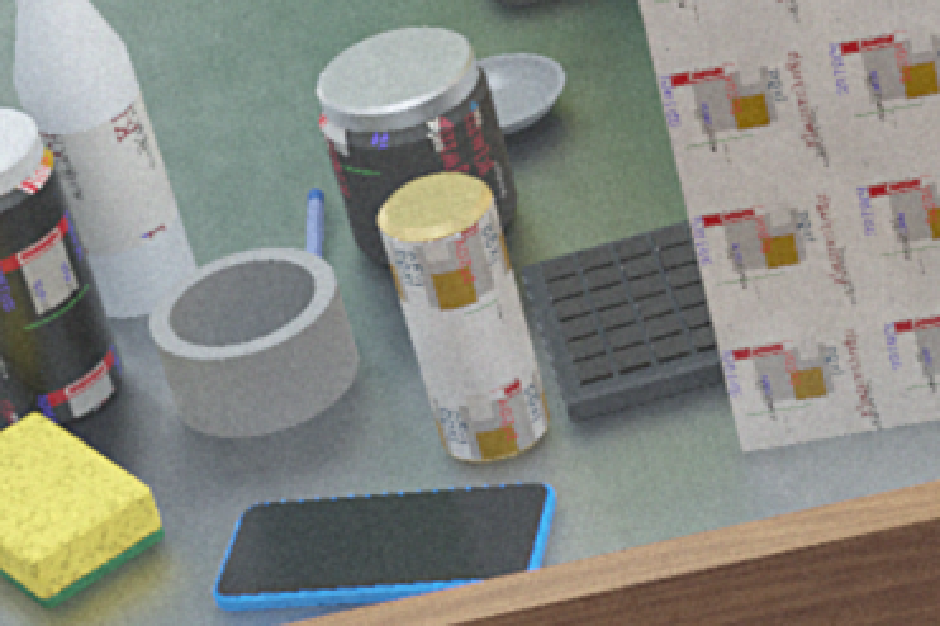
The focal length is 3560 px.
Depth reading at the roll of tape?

~173 centimeters.

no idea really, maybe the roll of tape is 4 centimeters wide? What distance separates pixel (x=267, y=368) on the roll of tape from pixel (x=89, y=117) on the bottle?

~18 centimeters.

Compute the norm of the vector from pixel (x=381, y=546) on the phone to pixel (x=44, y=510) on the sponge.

~17 centimeters.

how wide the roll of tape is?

~9 centimeters.

